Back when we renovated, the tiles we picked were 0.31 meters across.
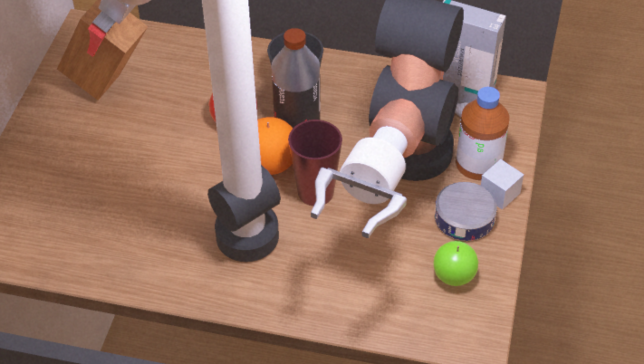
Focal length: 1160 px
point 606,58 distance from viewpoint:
2.95 meters
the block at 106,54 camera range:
1.66 meters
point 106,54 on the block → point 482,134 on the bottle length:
0.55 meters
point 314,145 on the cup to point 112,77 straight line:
0.33 meters
